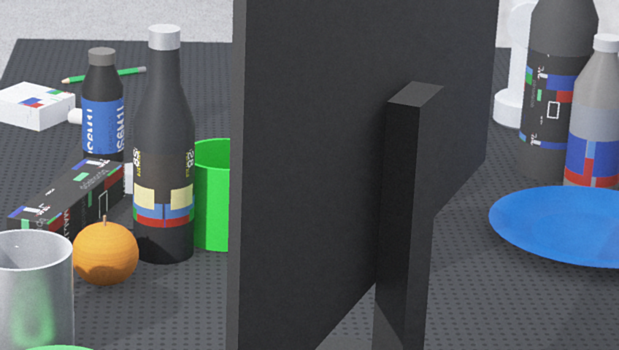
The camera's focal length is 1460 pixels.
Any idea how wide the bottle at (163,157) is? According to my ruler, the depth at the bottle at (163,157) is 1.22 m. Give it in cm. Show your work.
Distance from the camera ≈ 122.0 cm (given)
Opposite edges: (133, 144), (194, 144)
Size in pixels = 194 - 133 = 61 px
Physical size = distance from the camera × size in pixels / focal length = 122.0 × 61 / 1460 = 5.1 cm
